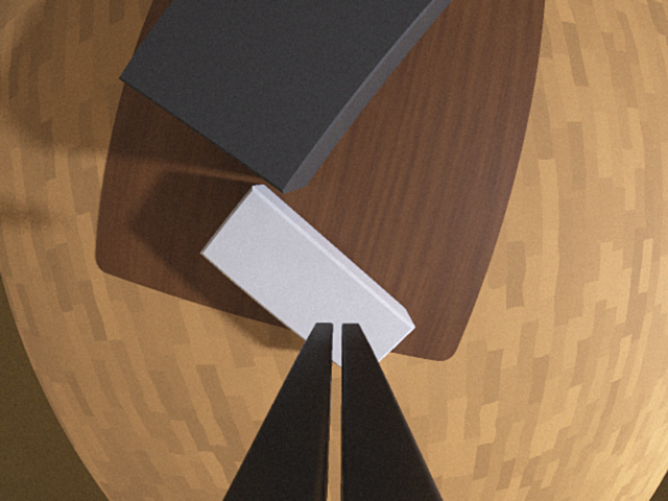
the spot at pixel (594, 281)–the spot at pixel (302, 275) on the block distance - 19.7 cm
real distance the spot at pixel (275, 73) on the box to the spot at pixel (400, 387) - 18.7 cm
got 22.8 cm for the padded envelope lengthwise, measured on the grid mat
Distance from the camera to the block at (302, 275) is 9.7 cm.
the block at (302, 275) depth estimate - 9.7 cm
